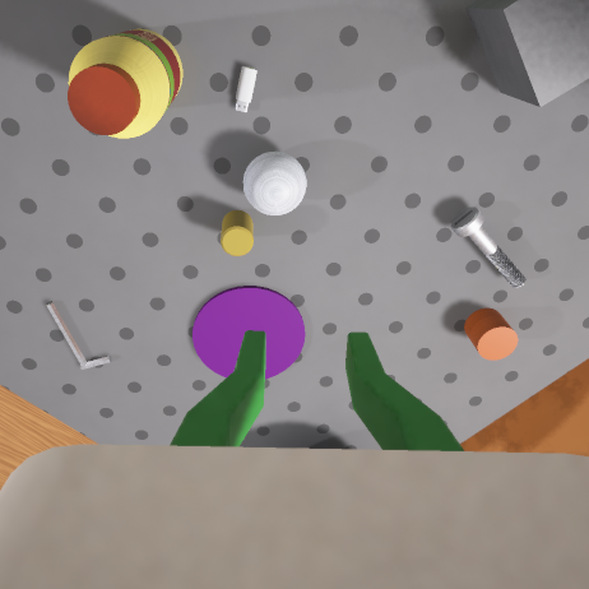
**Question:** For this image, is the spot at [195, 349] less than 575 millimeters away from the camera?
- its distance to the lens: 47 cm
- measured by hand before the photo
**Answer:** Yes

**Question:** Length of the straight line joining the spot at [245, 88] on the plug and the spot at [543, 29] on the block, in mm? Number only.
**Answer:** 189

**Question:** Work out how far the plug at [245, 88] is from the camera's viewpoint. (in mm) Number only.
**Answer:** 358

